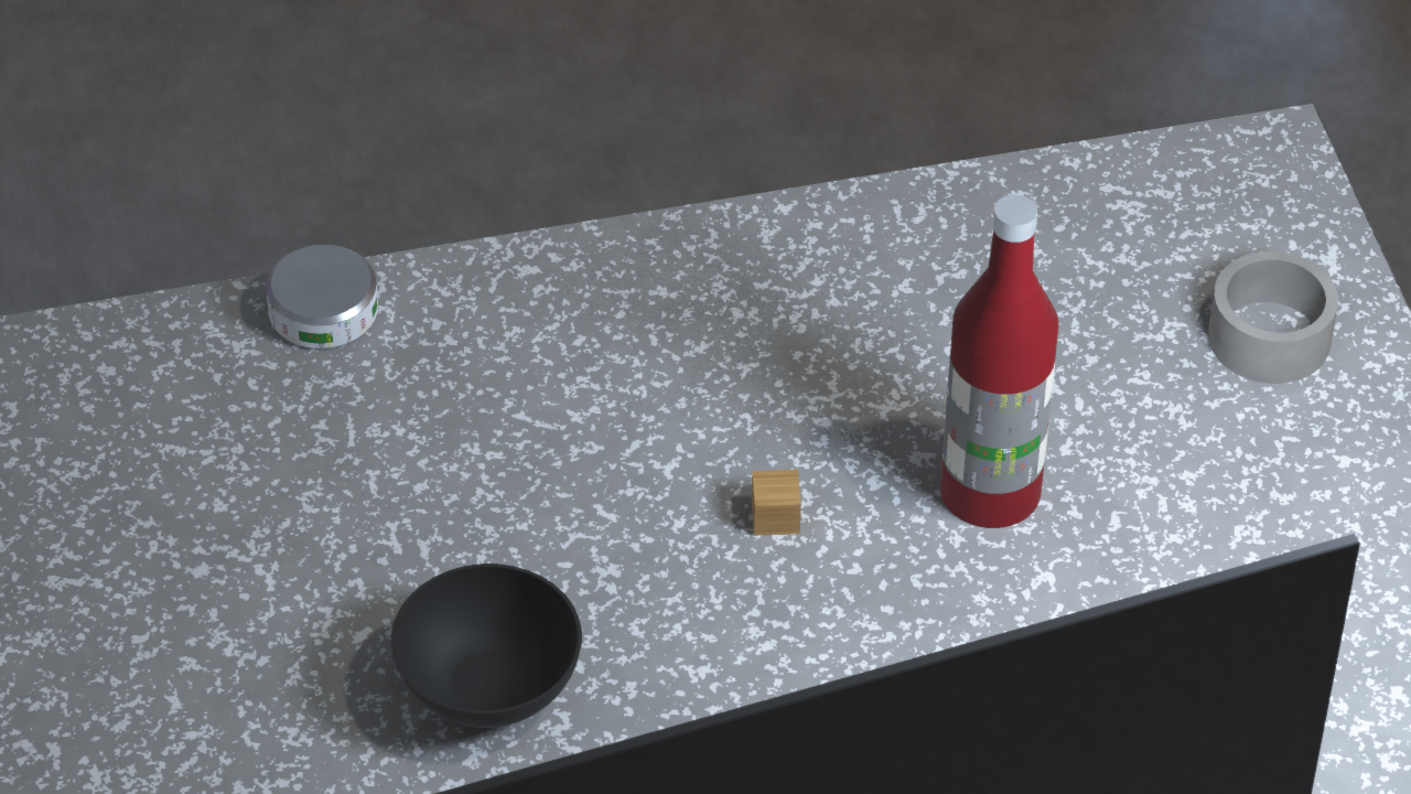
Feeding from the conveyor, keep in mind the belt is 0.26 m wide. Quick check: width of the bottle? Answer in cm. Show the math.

Distance ≈ 305.1 cm
Endpoints: (950, 357), (1054, 365)
Size in pixels = √((1054 - 950)² + (365 - 357)²) = 104 px
Focal length ≈ 4250 px
Real size = distance · size in pixels / focal length = 305.1 · 104 / 4250 = 7.5 cm
